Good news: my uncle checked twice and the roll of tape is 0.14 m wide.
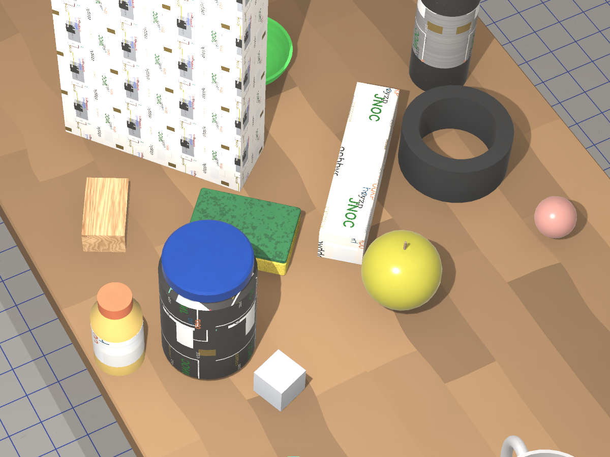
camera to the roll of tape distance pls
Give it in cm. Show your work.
Physical span ~ 14.0 cm (your figure)
Edges: (400, 136), (510, 151)
Span in pixels = sqrt((510 - 400)**2 + (151 - 136)**2) = 111 px
Focal length ~ 1800 px
Depth = focal length * physical span / span in pixels = 1800 * 14.0 / 111 = 227.0 cm
